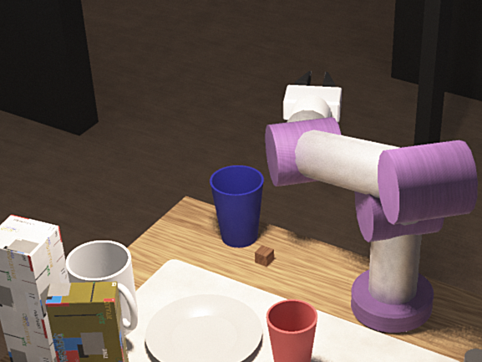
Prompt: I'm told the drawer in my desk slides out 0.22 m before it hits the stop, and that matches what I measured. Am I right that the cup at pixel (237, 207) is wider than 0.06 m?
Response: yes

